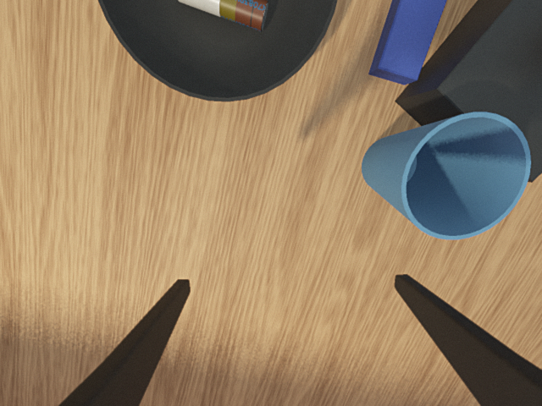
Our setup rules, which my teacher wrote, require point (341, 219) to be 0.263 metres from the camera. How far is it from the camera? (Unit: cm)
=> Point (341, 219) sits about 25.8 centimeters away.
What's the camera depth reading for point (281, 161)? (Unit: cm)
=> That's 24 centimeters.
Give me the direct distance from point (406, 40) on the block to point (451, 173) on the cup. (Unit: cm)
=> They're about 11.8 centimeters apart.
